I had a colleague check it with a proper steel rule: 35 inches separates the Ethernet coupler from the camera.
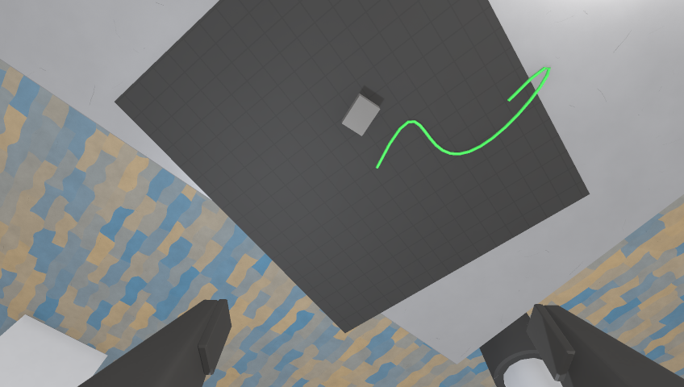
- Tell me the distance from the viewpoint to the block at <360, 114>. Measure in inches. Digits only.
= 13.8
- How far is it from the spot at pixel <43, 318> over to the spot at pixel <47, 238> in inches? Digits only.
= 14.9
